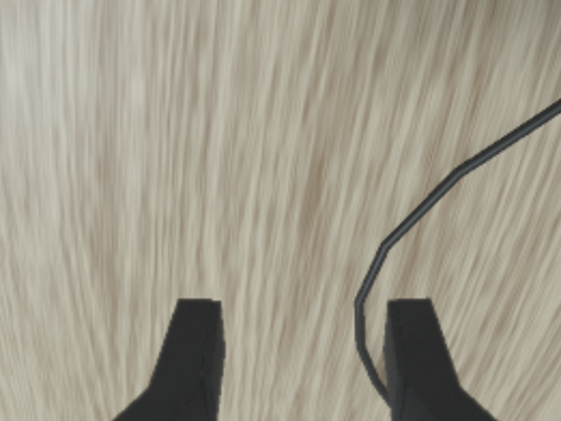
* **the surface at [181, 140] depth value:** 204mm.
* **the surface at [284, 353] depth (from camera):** 254mm.
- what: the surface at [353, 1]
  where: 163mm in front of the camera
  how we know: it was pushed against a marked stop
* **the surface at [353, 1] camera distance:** 163mm.
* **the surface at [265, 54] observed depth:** 172mm.
